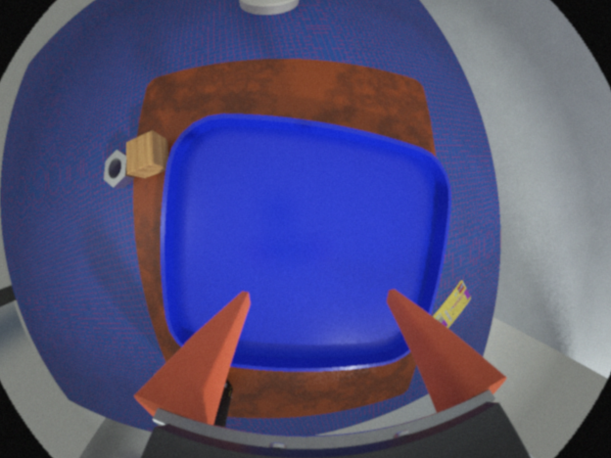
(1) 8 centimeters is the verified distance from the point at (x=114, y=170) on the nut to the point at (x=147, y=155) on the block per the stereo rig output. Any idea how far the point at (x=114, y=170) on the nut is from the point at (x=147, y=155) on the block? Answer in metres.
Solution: 0.08m
